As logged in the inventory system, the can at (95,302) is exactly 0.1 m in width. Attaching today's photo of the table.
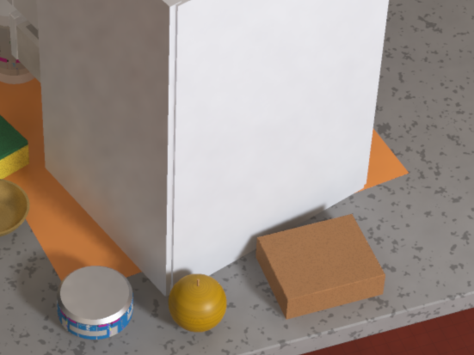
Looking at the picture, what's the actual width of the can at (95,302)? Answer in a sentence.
For the can at (95,302), the width is 0.1 m.
